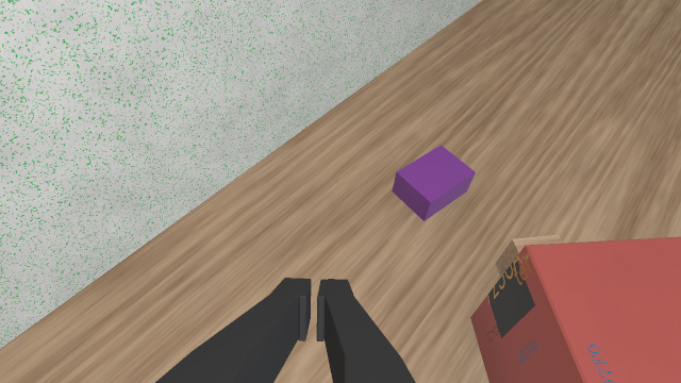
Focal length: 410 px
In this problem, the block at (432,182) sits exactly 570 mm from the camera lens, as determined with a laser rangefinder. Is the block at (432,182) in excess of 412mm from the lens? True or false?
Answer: True
